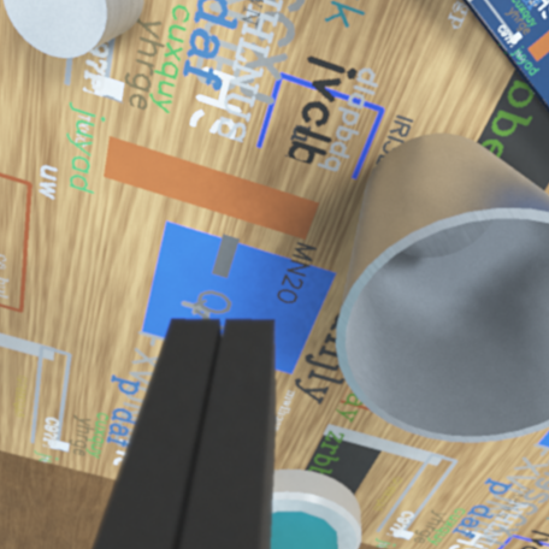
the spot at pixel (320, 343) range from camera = 30.4 cm
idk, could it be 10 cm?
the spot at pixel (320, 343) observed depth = 30.4 cm
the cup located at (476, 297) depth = 23.6 cm
